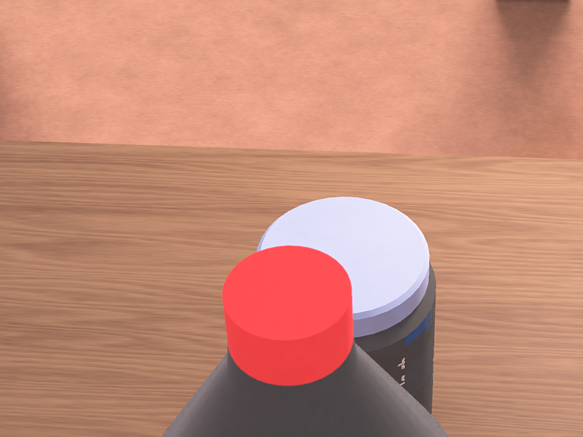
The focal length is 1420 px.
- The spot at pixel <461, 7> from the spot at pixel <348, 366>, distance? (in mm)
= 2020
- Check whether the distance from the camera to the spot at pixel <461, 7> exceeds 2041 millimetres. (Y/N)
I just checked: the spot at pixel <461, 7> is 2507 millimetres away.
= Y
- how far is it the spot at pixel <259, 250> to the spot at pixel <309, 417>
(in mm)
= 317
